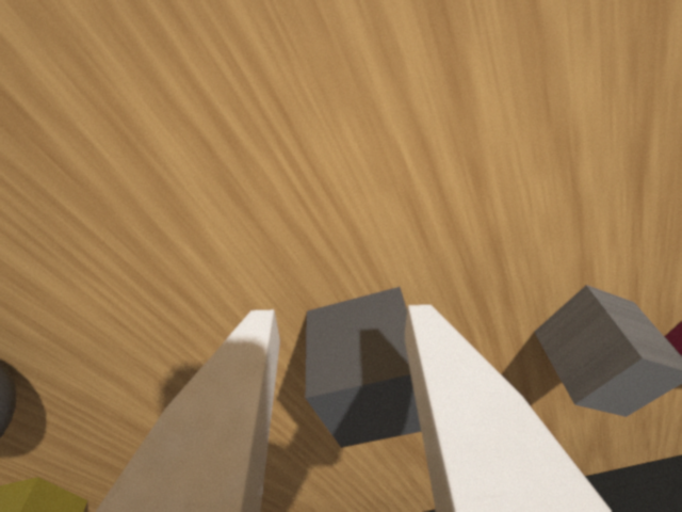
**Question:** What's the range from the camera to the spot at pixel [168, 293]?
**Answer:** Approx. 0.177 m.

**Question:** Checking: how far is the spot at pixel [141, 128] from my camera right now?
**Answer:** Approx. 0.129 m.

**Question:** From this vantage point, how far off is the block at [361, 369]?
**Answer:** Approx. 0.155 m.

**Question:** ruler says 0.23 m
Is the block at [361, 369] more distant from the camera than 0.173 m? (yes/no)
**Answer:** Yes.

